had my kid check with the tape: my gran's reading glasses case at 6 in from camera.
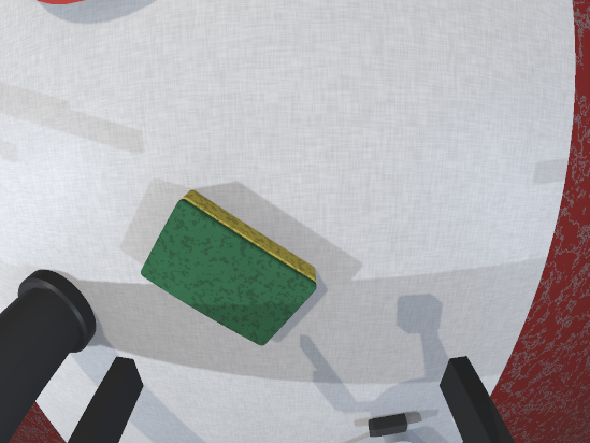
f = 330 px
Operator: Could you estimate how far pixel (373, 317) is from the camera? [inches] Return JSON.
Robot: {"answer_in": 10.2}
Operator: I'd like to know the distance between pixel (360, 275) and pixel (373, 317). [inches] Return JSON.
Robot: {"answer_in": 1.7}
